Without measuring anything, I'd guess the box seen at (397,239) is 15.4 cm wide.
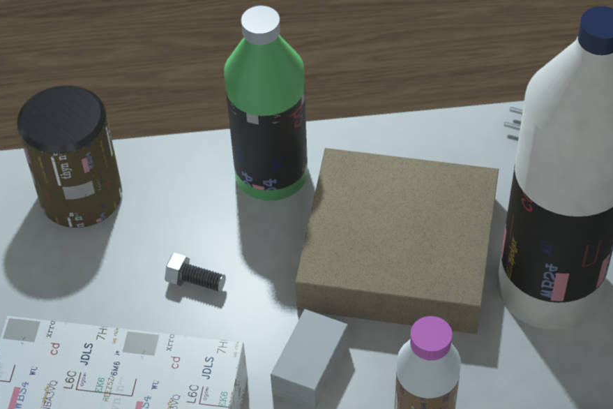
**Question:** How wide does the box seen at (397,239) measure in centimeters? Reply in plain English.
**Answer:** About 15.1 centimetres across.

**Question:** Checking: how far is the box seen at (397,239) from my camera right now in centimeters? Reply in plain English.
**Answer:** The box seen at (397,239) sits about 118.4 centimetres away.

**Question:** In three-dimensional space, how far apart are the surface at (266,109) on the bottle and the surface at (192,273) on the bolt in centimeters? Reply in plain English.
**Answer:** About 15.2 centimetres.

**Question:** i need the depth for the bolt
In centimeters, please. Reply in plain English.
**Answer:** I'd say 119.7 centimetres.

